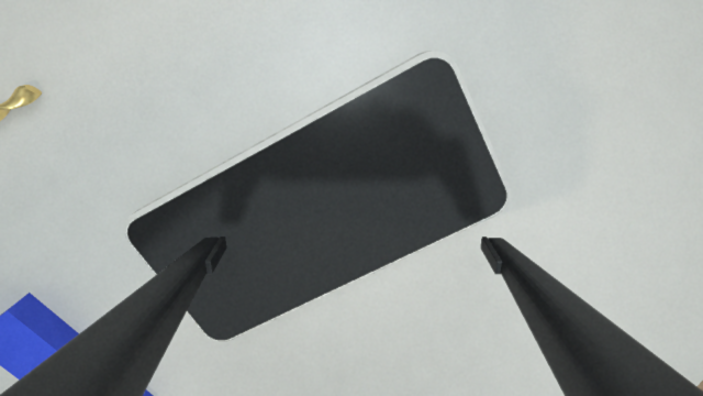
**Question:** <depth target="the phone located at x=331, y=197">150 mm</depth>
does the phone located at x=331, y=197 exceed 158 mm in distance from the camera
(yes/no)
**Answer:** No

